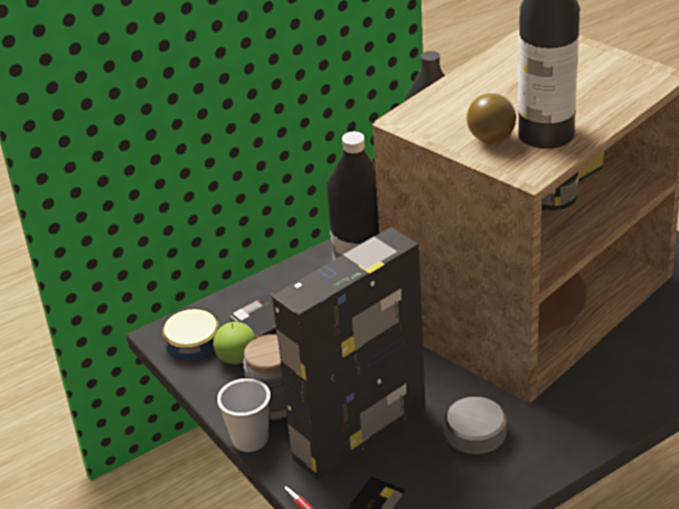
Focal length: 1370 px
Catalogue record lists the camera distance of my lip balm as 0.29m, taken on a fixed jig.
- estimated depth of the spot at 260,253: 2.7m
